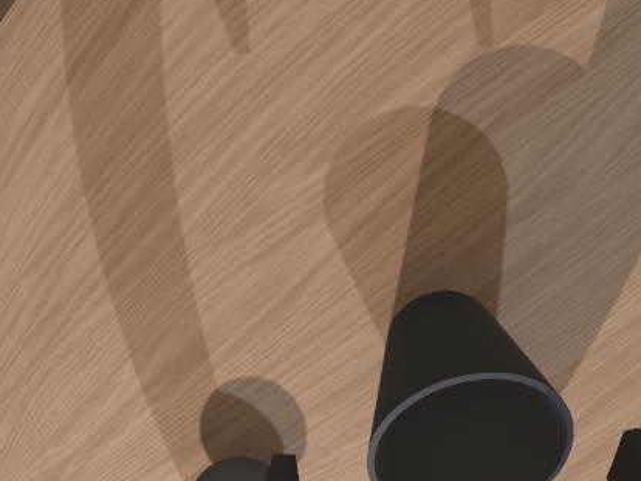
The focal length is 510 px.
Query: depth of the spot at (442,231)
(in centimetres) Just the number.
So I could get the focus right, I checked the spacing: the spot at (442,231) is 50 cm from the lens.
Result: 50
